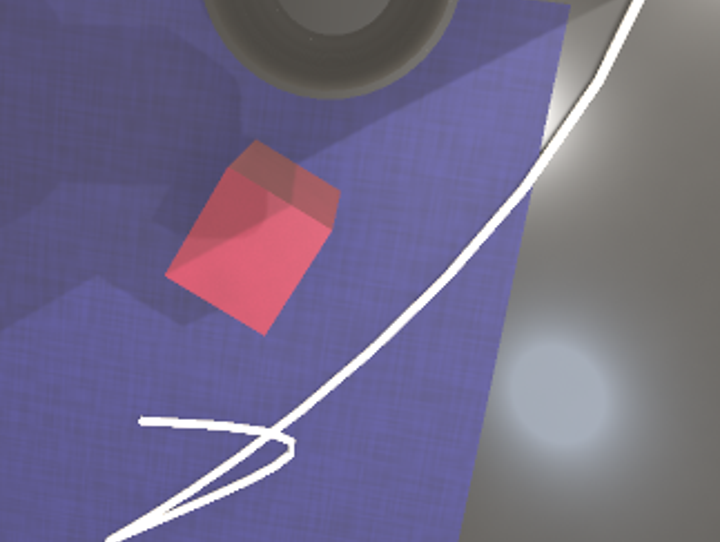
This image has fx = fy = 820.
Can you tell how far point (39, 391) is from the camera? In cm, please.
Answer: 36.9 cm
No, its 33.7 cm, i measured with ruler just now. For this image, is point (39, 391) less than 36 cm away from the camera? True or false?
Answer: true
